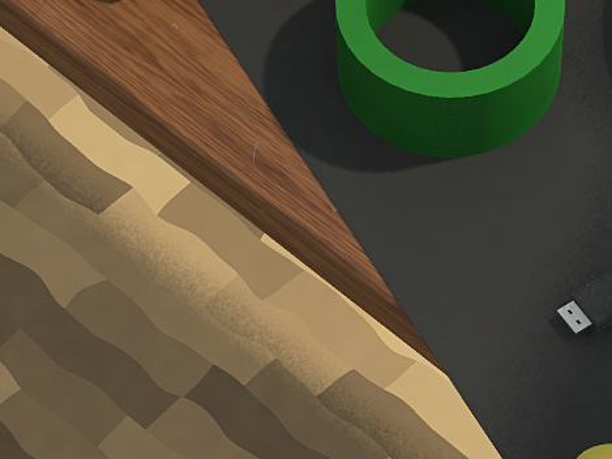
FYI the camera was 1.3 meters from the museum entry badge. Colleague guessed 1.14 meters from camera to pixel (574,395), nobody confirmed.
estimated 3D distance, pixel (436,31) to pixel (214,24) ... 0.1 meters
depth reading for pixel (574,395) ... 1.42 meters
